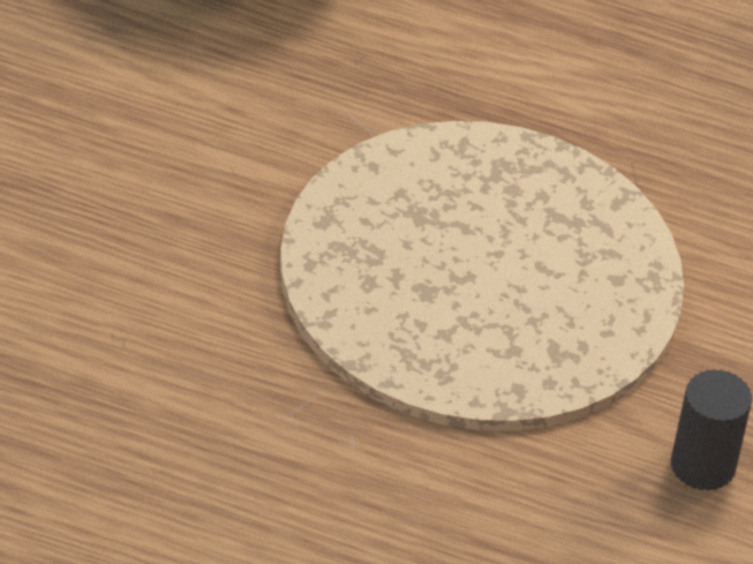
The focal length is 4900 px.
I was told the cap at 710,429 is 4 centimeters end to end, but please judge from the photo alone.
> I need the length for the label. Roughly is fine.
My estimate is 3 centimeters.
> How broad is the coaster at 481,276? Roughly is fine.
It's about 10 centimeters across.
